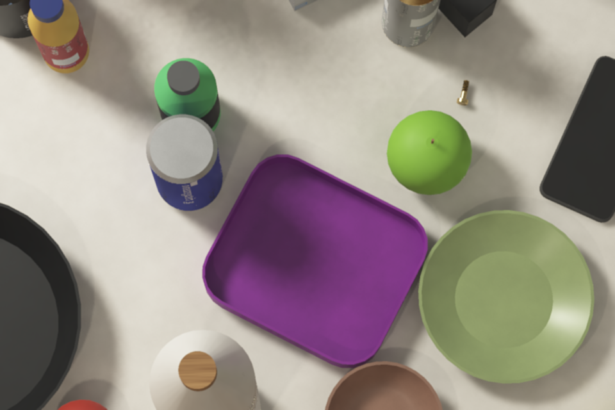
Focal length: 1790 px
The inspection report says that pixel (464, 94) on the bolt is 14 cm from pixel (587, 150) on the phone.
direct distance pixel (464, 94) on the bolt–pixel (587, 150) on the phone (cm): 14
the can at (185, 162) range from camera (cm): 171
